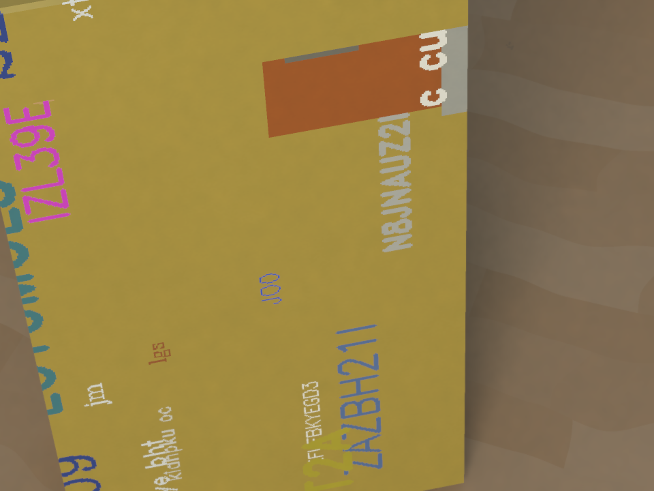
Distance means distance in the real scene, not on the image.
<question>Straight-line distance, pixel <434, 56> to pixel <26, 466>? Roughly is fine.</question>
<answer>about 0.18 meters</answer>
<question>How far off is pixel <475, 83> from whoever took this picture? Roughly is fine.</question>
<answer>about 0.64 meters</answer>
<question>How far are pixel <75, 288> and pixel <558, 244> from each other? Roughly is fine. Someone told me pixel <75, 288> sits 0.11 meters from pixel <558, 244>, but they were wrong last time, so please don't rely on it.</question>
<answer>about 0.17 meters</answer>
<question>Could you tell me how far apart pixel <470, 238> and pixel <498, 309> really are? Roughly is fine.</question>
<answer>about 0.02 meters</answer>
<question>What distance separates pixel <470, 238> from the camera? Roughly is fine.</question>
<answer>about 0.61 meters</answer>
